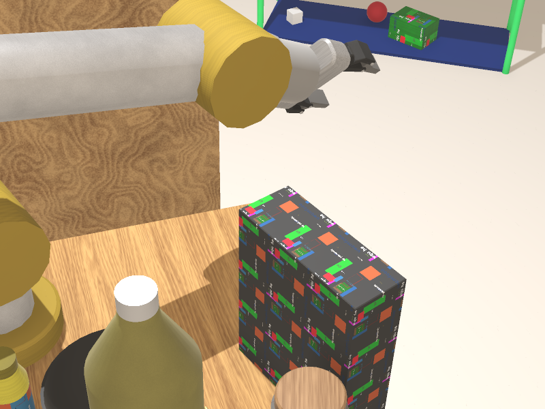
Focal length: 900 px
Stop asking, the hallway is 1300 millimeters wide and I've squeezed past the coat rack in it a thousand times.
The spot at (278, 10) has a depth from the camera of 2975 millimeters.
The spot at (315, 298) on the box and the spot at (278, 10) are 2286 millimeters apart.
